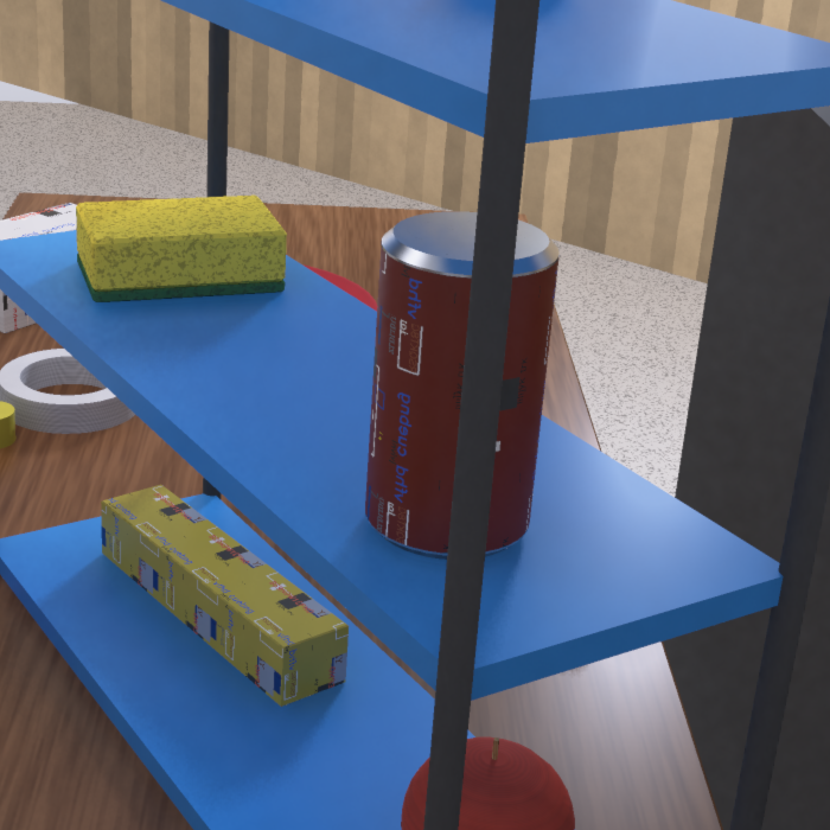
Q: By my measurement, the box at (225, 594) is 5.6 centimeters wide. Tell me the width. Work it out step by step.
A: Real size = 5.6 cm, as given
No estimate is needed, so the answer is 5.6 cm.
